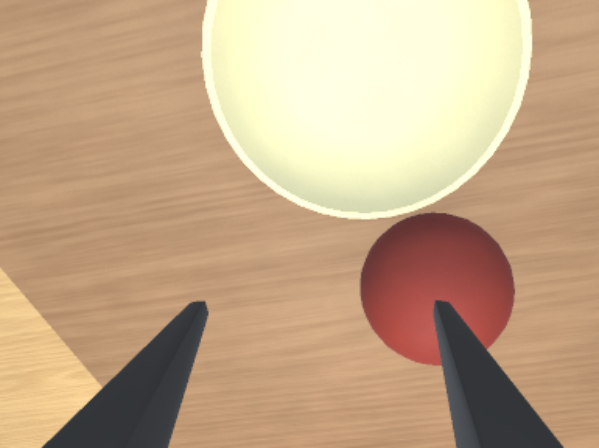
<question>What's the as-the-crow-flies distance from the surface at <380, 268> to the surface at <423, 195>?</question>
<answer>I get 3.6 cm.</answer>
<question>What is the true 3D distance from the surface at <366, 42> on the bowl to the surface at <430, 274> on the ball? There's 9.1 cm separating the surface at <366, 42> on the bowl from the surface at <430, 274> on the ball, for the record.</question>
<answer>It comes to 9.1 cm.</answer>
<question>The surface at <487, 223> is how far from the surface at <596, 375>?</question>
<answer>15 cm</answer>
